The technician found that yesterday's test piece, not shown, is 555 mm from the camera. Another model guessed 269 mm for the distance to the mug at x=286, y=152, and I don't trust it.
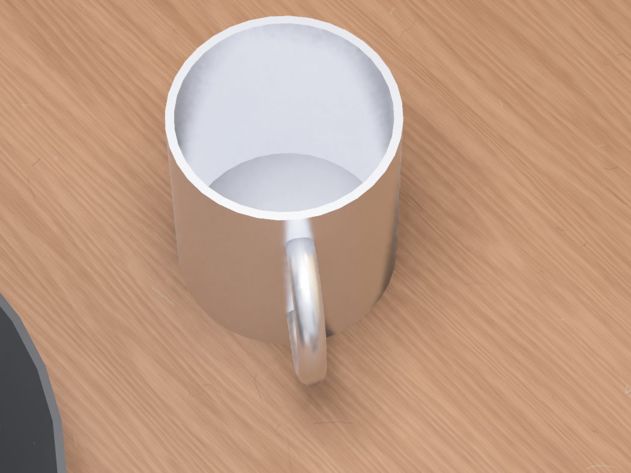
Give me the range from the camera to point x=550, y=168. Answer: Maybe 1029 mm.
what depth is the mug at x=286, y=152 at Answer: Depth: 1028 mm.
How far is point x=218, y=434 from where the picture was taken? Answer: Roughly 978 mm from the viewpoint.
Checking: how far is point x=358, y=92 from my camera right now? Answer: The camera is 971 mm from point x=358, y=92.
